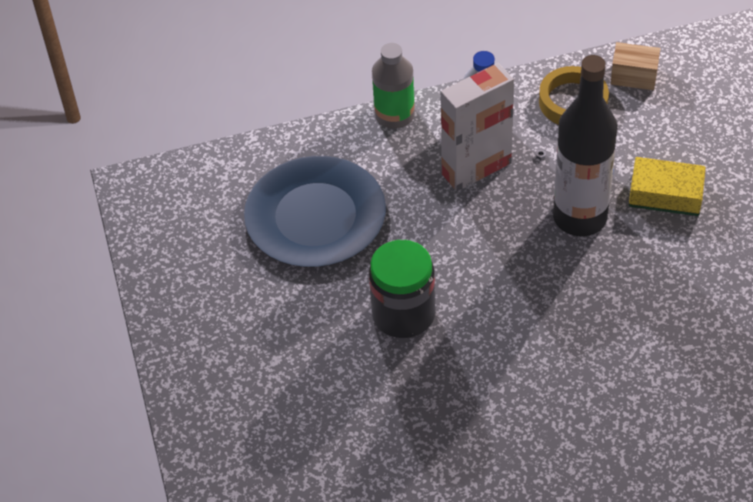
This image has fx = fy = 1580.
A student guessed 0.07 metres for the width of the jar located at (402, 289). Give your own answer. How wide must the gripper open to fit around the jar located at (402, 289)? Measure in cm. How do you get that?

Distance: about 198.5 cm
Opposite edges: (370, 290), (434, 287)
Size in the image = sqrt((434 - 370)^2 + (290 - 287)^2) = 64 px
Actual size = distance * size in the image / focal length = 198.5 * 64 / 1580 = 8.0 cm
